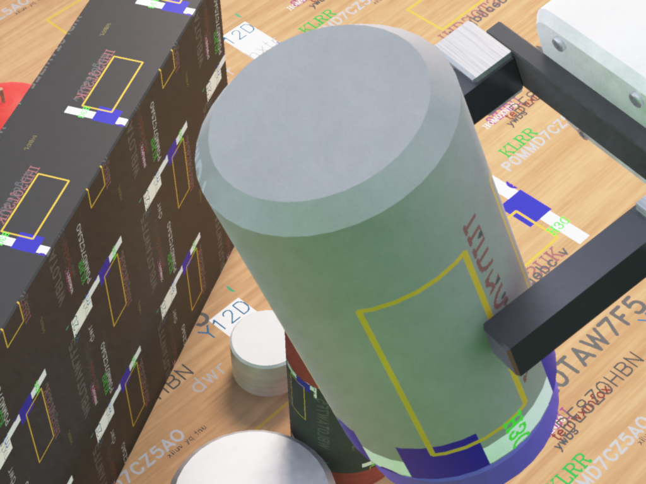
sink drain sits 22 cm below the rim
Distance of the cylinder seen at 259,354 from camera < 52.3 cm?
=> no
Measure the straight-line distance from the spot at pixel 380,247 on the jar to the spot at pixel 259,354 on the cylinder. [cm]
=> 45.5
